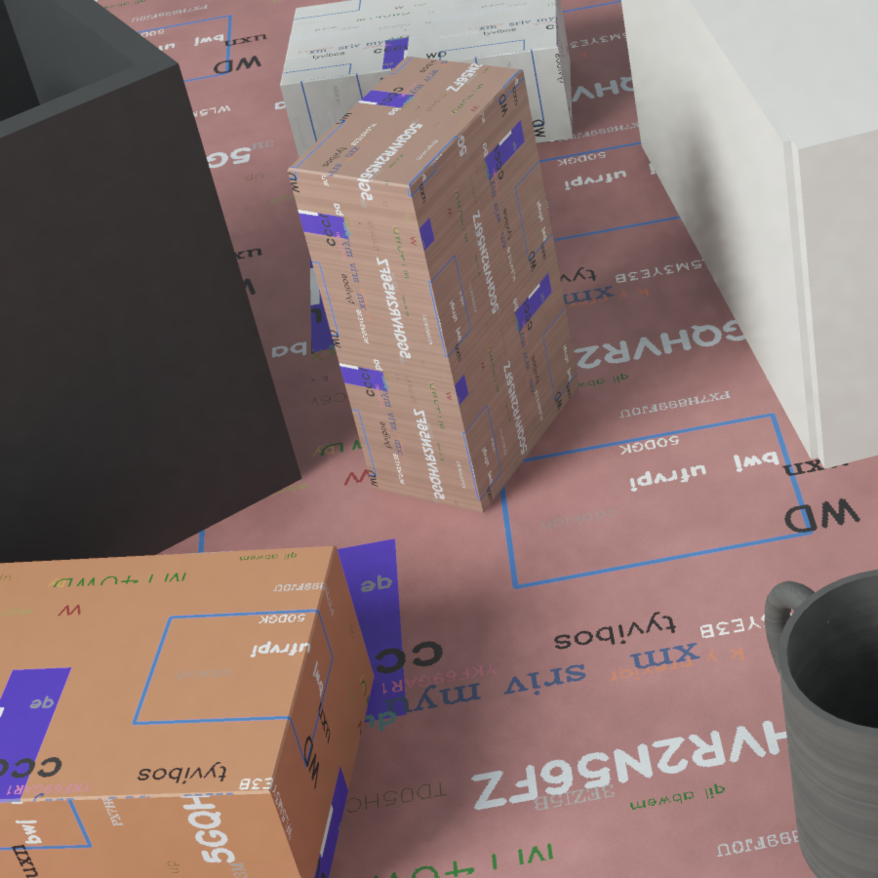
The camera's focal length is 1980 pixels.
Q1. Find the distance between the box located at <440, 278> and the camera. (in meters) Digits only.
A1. 0.823

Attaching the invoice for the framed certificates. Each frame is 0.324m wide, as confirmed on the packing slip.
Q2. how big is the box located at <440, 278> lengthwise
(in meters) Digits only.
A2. 0.2

